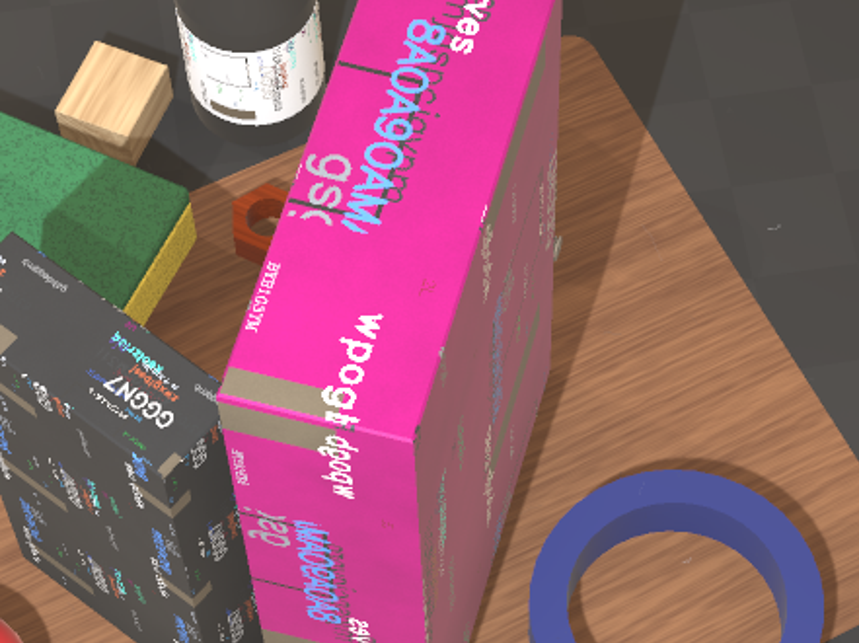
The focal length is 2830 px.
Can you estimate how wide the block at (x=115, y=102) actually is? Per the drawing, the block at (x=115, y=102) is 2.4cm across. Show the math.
Real size = 2.4 cm, as given
There's nothing to calculate: the width is 2.4 cm.
